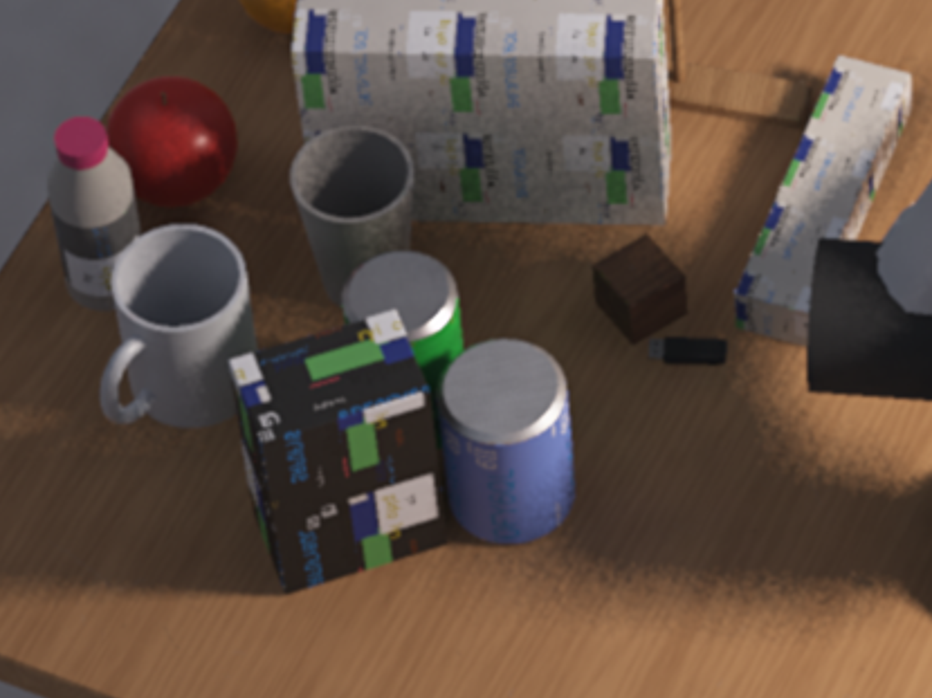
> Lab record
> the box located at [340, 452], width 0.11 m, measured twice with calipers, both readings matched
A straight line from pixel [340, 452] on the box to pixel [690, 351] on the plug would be 0.28 m long.
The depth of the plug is 3.73 m.
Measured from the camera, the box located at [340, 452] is 3.53 m away.
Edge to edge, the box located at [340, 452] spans 0.11 m.
